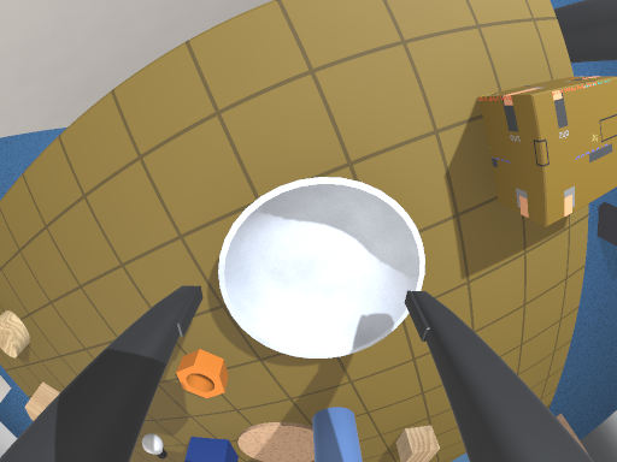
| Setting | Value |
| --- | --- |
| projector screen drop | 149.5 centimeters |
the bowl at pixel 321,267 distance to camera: 16.2 centimeters
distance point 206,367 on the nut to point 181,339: 2.7 centimeters
